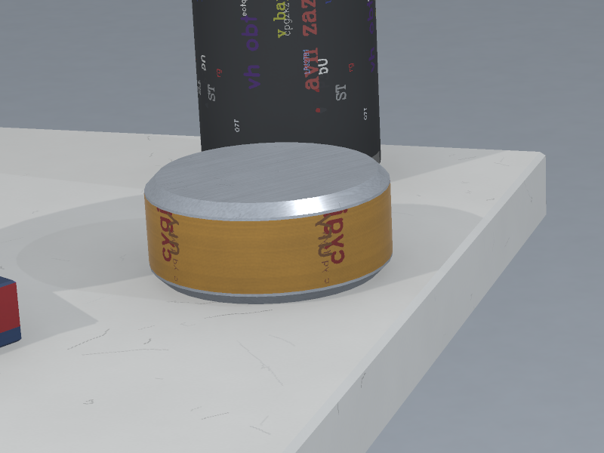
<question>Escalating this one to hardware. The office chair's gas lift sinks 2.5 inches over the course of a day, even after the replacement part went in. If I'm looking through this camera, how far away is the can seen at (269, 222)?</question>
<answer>24.3 inches</answer>
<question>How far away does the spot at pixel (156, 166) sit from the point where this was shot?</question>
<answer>31.5 inches</answer>
